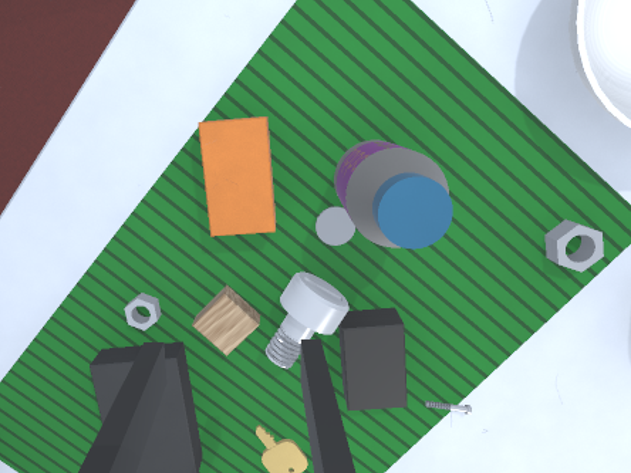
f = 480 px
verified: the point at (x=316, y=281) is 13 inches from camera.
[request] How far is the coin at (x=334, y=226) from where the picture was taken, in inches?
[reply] 13.2
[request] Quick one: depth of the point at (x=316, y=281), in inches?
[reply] 13
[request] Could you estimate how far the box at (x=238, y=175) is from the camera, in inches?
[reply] 11.5
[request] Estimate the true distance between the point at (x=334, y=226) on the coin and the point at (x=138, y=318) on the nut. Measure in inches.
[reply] 6.2
